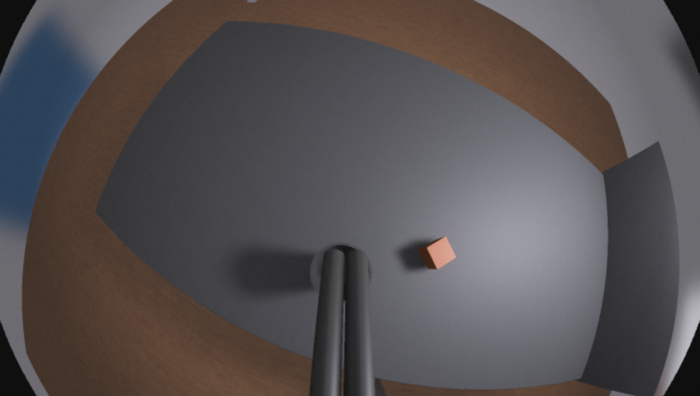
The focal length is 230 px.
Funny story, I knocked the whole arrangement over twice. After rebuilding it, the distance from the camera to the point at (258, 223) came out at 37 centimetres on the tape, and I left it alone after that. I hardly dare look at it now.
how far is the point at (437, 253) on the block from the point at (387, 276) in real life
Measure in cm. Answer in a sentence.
It comes to 8.9 centimetres.
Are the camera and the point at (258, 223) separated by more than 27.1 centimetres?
yes
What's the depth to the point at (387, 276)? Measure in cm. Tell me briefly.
36 centimetres from the camera.
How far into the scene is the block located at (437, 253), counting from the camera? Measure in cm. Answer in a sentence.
That's 33.7 centimetres.
